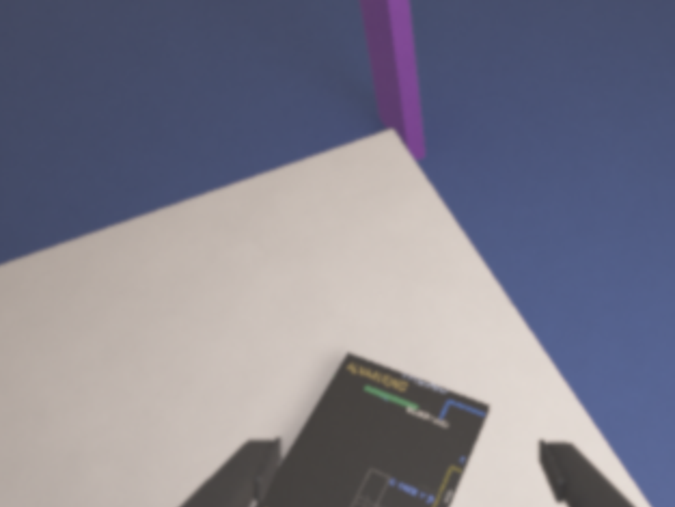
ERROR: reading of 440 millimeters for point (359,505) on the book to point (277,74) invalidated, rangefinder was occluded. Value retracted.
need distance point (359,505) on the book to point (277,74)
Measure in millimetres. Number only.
2507

